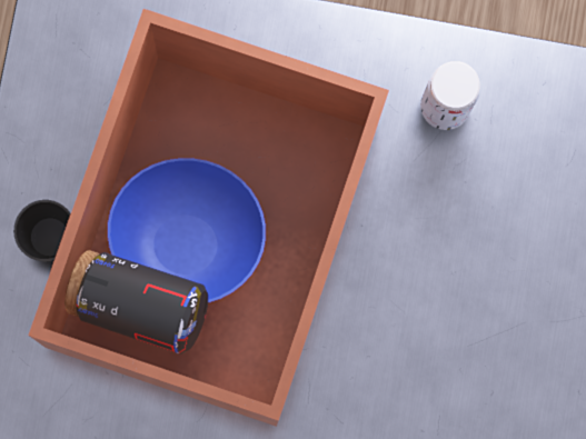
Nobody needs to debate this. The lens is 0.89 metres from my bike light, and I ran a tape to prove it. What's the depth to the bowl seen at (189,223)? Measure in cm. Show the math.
Actual size: about 18.4 cm
Edges: (122, 188), (259, 256)
Size in the image = sqrt((259 - 122)^2 + (256 - 188)^2) = 153 px
Focal length: about 2290 px
Depth = focal length * actual size / size in the image = 2290 * 18.4 / 153 = 275.4 cm
